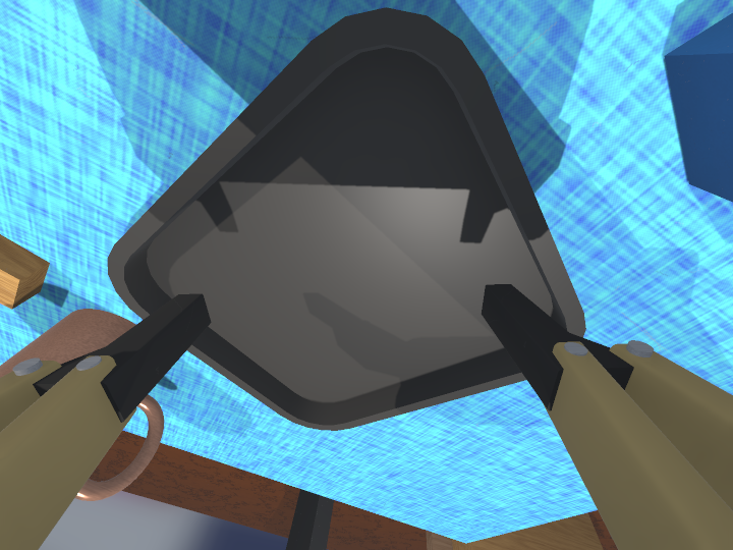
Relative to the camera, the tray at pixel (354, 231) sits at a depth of 142 millimetres.
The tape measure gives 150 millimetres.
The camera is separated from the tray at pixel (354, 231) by 150 millimetres.
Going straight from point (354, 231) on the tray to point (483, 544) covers 1675 millimetres.
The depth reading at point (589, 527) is 1620 millimetres.
